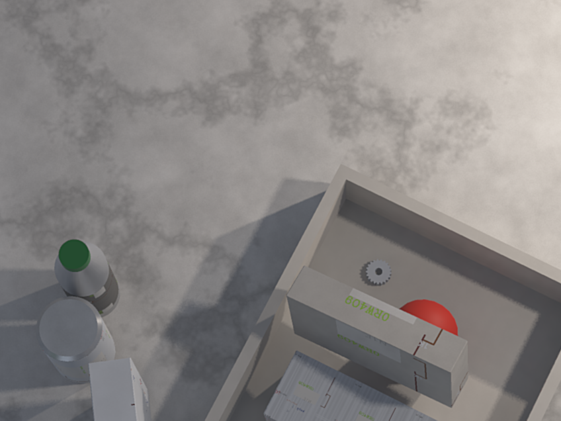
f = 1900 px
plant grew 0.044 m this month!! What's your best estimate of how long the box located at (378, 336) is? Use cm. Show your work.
Distance ~ 187.5 cm
Endpoints: (288, 293), (467, 378)
Size in the image = sqrt((467 - 288)**2 + (378 - 293)**2) = 198 px
Real size = distance * size in the image / focal length = 187.5 * 198 / 1900 = 19.5 cm
